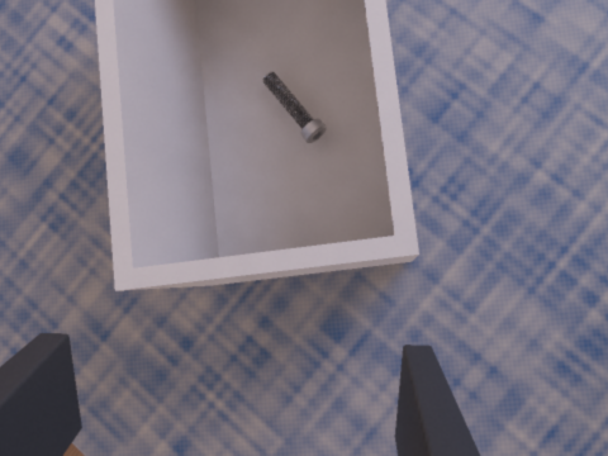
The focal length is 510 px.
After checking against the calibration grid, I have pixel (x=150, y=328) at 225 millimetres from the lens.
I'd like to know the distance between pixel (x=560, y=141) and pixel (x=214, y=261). 147 millimetres
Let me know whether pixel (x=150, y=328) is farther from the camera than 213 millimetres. Yes
